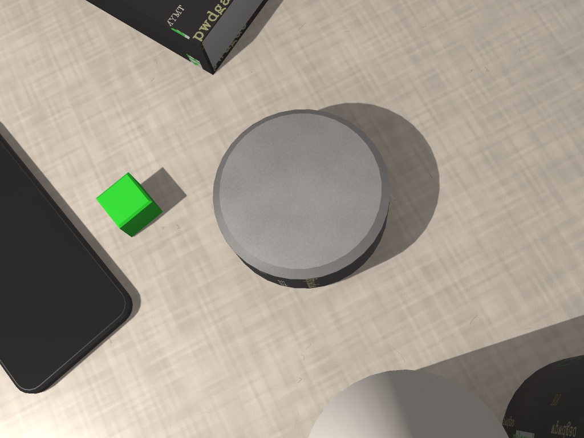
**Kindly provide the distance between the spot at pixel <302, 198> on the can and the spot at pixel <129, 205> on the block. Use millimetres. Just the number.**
90

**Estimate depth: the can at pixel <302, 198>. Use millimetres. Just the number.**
317

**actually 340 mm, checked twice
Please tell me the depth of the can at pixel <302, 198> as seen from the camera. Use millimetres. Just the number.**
340

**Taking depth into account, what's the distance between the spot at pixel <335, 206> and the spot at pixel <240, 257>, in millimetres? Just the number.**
54

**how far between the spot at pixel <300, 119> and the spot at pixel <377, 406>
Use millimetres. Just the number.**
199

